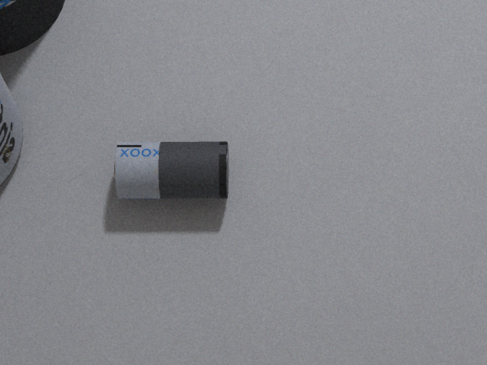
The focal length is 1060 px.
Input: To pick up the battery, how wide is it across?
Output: The battery measures 2.5 centimeters across.
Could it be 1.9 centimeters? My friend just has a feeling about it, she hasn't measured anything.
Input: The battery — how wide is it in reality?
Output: The span of the battery from edge to edge is 2.5 centimeters.
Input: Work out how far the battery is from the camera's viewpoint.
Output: The camera sees the battery at a depth of 47.3 centimeters.
